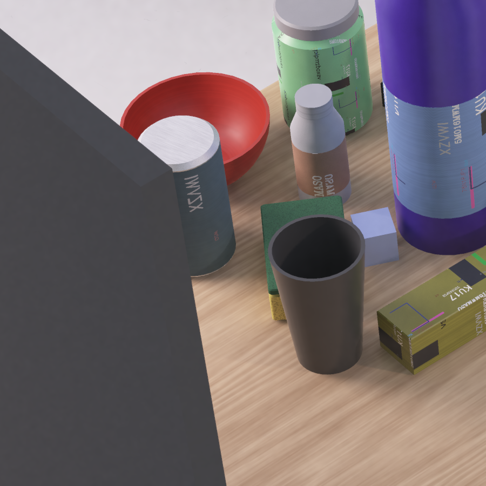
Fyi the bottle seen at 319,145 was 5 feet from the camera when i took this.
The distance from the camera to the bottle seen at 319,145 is 5 feet.
